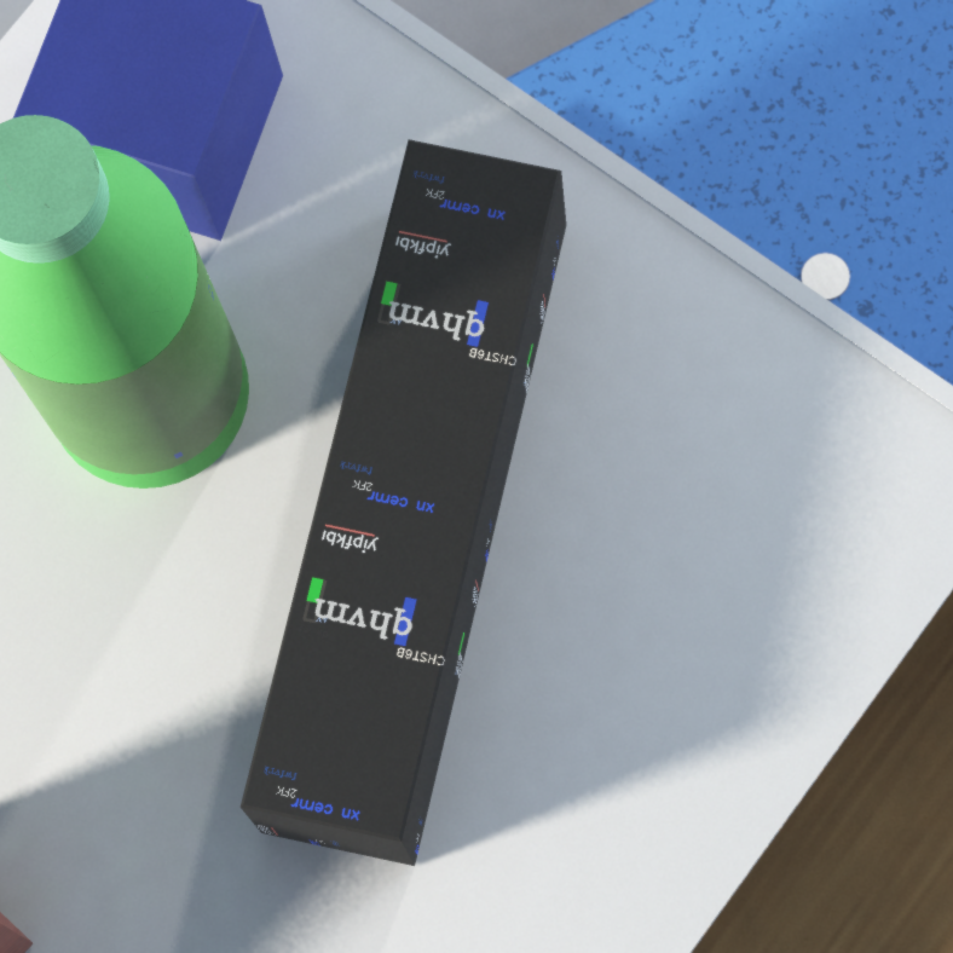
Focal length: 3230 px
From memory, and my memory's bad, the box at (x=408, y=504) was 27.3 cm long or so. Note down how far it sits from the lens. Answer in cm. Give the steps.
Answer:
Physical span ~ 18.2 cm
Edges: (325, 845), (488, 156)
Span in pixels = sqrt((488 - 325)**2 + (845 - 156)**2) = 708 px
Depth = focal length * physical span / span in pixels = 3230 * 18.2 / 708 = 83.0 cm
